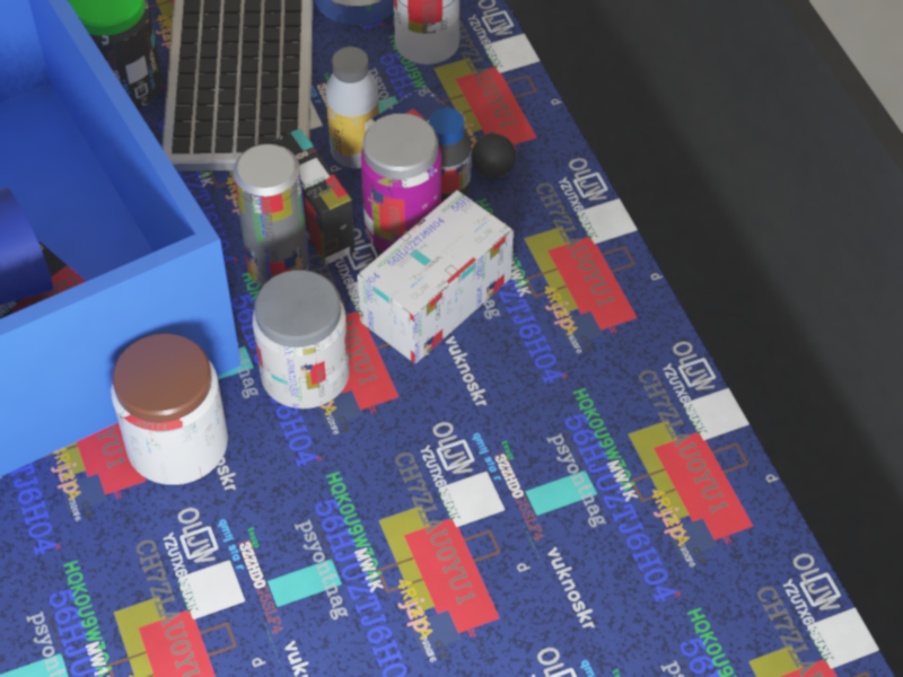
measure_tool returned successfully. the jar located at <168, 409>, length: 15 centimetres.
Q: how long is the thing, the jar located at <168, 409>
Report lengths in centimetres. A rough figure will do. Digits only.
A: 15
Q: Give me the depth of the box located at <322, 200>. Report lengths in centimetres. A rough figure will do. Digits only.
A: 192
